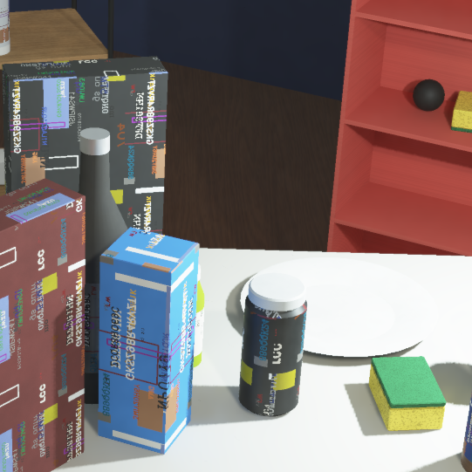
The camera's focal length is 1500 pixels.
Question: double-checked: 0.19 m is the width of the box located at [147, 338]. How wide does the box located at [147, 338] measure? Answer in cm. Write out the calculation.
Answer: True size ~ 19.0 cm (your figure)
So the width is 19.0 cm.
